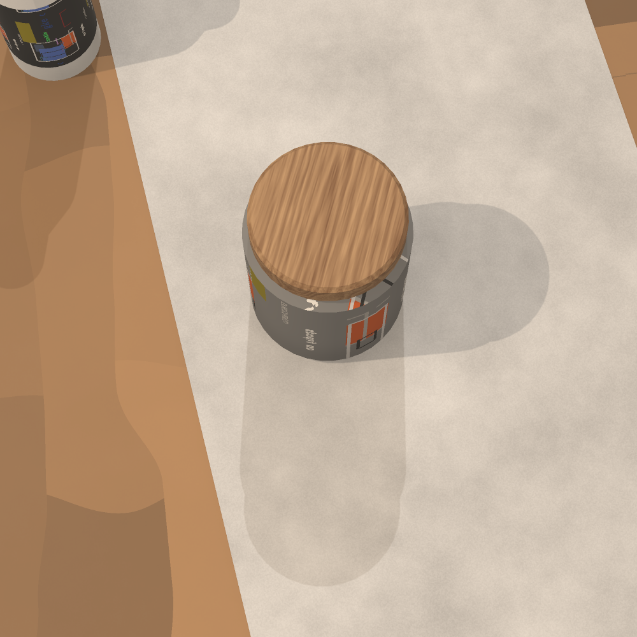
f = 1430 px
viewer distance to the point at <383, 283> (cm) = 63
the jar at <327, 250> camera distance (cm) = 62
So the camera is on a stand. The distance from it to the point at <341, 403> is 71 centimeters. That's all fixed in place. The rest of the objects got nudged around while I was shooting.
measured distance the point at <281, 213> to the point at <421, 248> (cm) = 13
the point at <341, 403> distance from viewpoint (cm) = 71
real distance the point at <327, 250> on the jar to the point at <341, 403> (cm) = 11
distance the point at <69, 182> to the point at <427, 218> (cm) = 19
